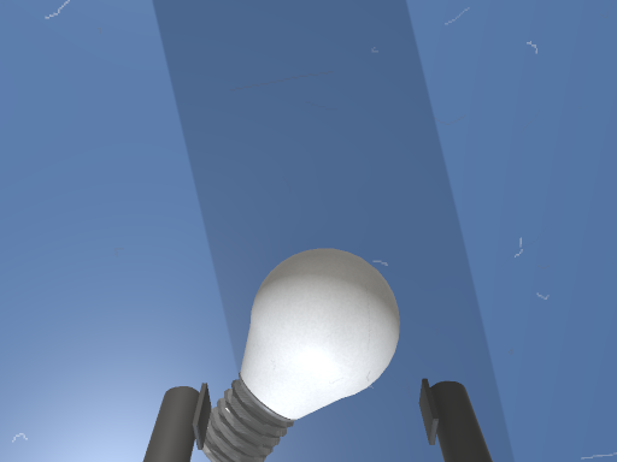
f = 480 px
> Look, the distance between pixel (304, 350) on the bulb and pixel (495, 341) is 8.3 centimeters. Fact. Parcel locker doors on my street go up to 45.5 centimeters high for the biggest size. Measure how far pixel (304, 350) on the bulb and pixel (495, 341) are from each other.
8.3 centimeters
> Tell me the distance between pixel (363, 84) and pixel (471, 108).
3.7 centimeters
